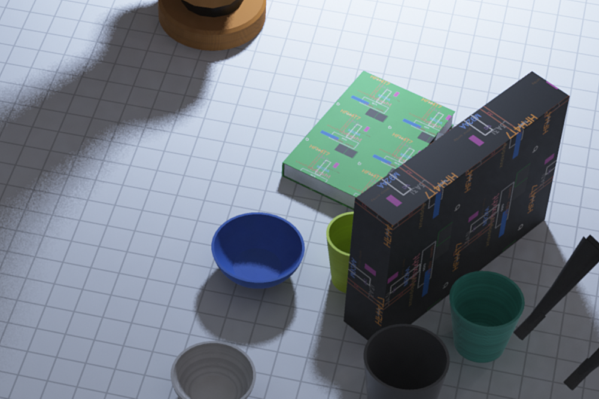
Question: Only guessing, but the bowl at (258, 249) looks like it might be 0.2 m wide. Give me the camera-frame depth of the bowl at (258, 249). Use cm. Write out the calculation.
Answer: True size ≈ 10.6 cm
Opposite edges: (212, 250), (304, 250)
Size in pixels = 304 − 212 = 92 px
Focal length ≈ 1910 px
Depth = focal length × true size ÷ size in pixels = 1910 × 10.6 ÷ 92 = 220.1 cm
